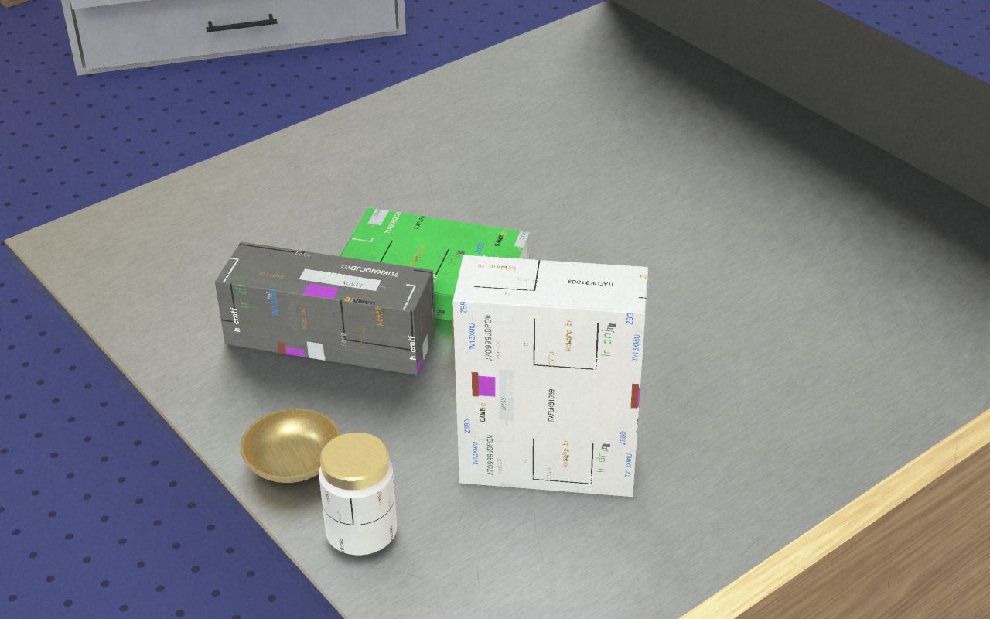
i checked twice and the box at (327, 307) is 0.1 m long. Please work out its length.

0.1 m.

